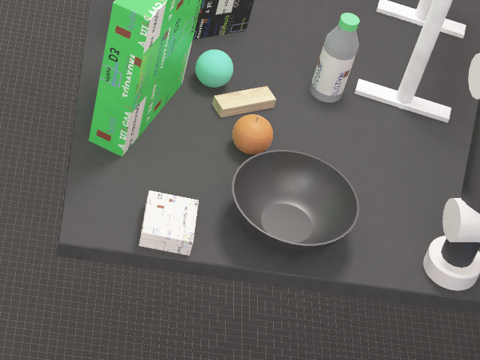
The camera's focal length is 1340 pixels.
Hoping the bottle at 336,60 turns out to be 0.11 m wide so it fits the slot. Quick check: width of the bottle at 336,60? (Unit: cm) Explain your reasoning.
Depth ≈ 211.2 cm
Endpoints: (321, 52), (352, 62)
Size in pixels = √((352 - 321)² + (62 - 52)²) = 33 px
Real size = depth · size in pixels / focal length = 211.2 · 33 / 1340 = 5.2 cm
